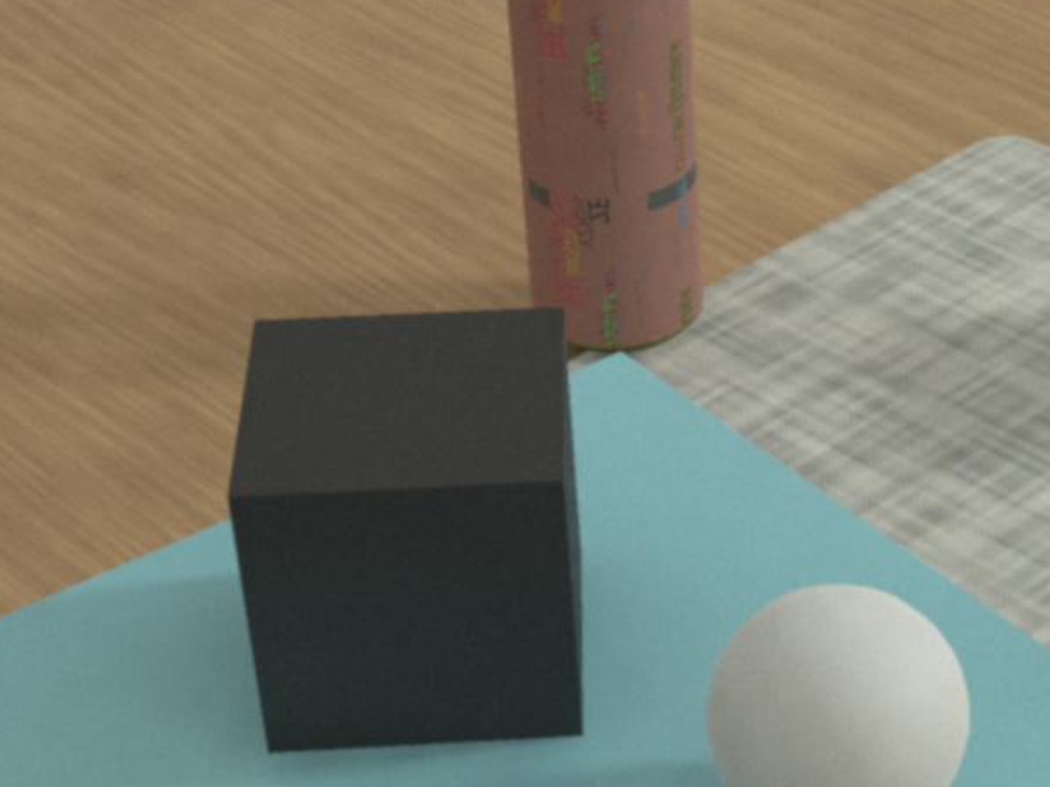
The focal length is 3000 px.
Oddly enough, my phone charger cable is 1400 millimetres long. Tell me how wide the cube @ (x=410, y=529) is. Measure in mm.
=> 60
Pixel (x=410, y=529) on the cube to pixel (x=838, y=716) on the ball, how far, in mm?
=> 86
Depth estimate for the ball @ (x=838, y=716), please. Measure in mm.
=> 510
